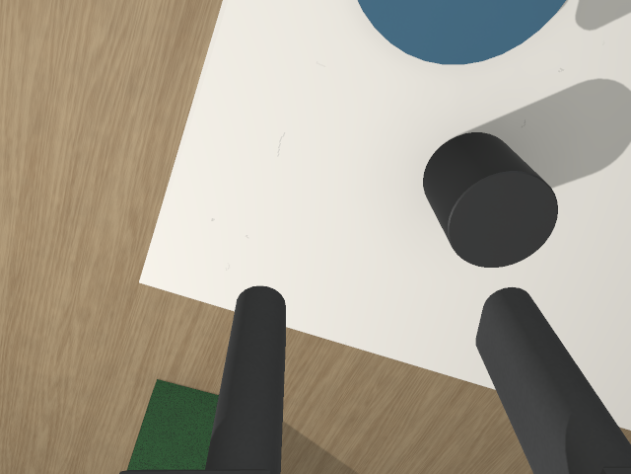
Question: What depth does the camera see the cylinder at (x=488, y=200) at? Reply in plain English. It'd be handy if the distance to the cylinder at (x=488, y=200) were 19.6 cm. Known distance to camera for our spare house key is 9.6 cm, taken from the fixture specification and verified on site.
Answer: Along the camera's viewing axis, the cylinder at (x=488, y=200) is 18.9 cm out.

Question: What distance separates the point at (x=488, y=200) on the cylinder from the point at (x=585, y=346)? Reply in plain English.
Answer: The point at (x=488, y=200) on the cylinder and the point at (x=585, y=346) are 15.5 cm apart.

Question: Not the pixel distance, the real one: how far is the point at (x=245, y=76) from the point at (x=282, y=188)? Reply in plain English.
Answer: Taking depth into account, the point at (x=245, y=76) and the point at (x=282, y=188) are 5.2 cm apart.

